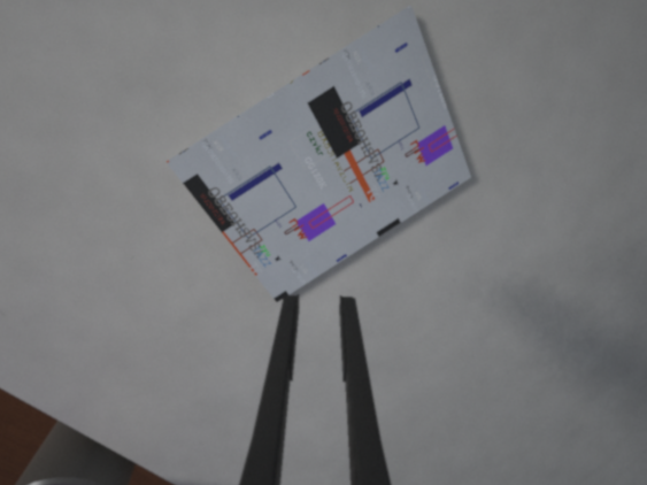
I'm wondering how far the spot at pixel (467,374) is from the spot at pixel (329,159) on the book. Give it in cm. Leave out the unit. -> 29.2
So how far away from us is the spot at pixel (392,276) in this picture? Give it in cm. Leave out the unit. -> 28.9
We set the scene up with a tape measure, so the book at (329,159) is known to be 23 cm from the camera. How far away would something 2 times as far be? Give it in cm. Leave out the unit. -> 46
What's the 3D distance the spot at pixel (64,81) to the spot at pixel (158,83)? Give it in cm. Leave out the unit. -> 5.1
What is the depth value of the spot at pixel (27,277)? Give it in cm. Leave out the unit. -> 21.9
